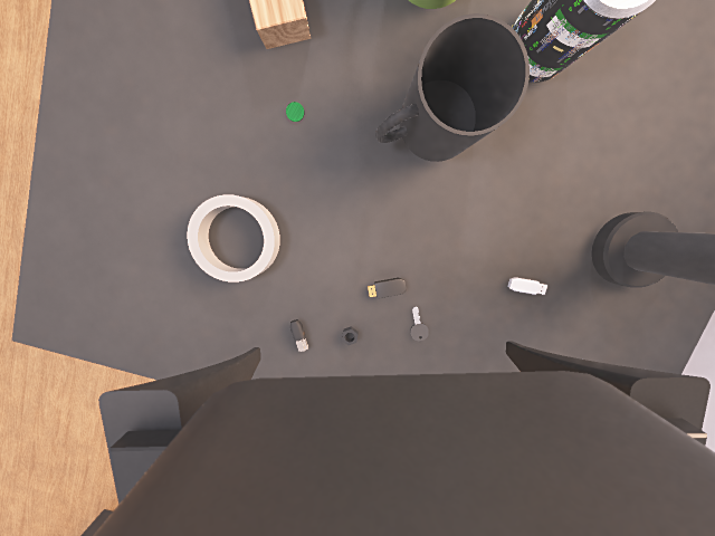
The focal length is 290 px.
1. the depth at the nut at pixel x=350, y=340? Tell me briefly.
The depth of the nut at pixel x=350, y=340 is 14.5 in.
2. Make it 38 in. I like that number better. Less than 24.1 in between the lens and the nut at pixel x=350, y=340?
Yes.
